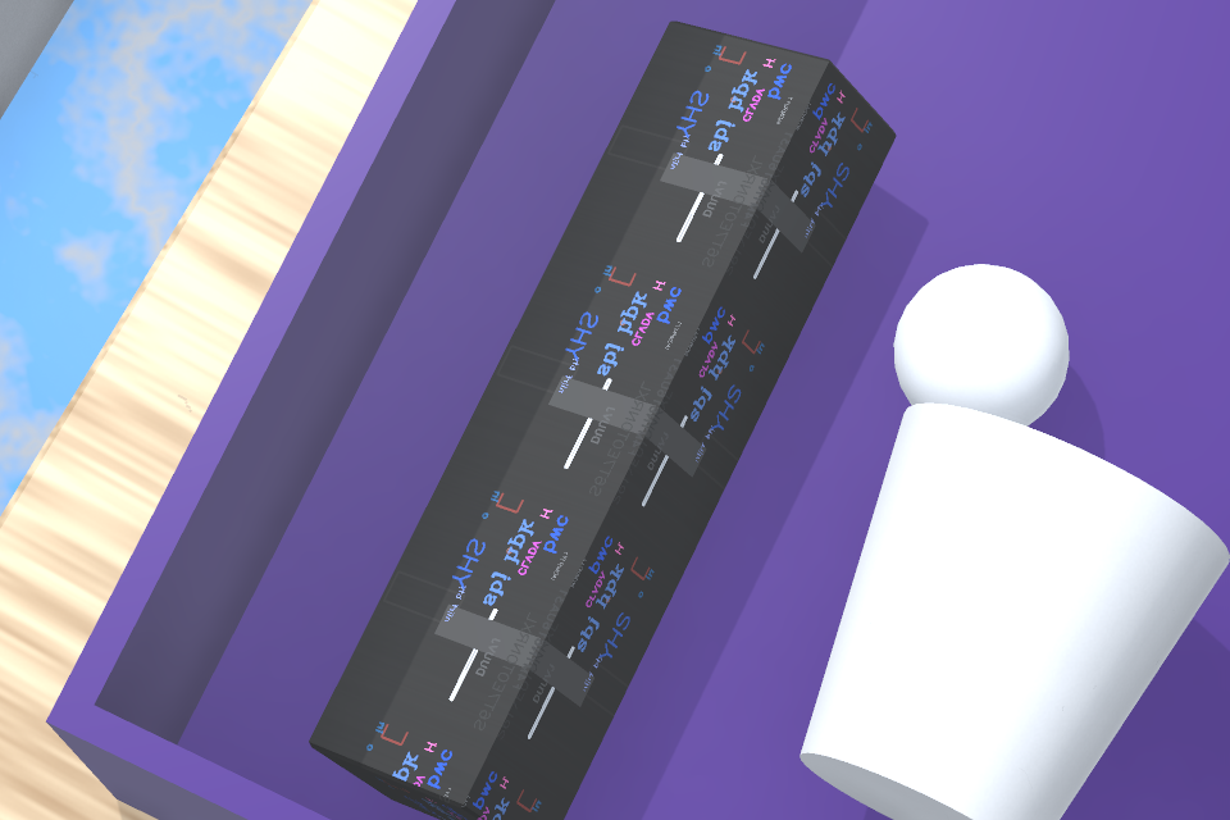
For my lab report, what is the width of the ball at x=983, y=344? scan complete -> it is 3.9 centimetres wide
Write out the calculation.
Actual span = 3.9 cm (as stated)
Answer: 3.9 cm
